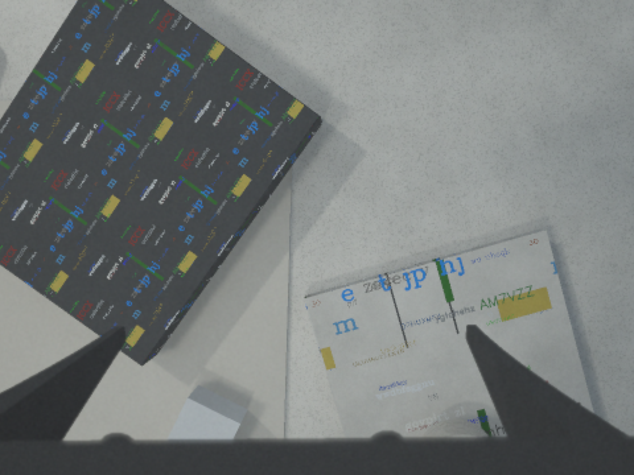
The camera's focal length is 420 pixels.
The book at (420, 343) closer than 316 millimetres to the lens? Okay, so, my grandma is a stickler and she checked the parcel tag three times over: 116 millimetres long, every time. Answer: yes
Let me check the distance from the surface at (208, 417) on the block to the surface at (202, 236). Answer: 114 millimetres
